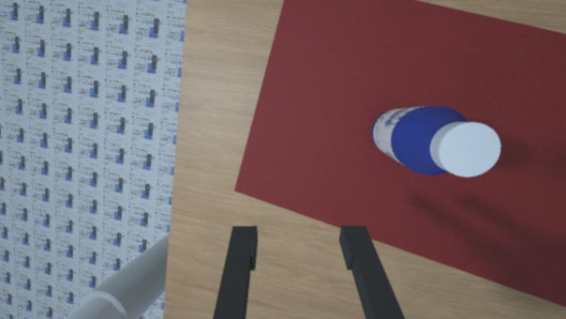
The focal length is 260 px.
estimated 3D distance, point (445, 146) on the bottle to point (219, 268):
34 centimetres
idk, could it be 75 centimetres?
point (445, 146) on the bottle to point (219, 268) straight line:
34 centimetres
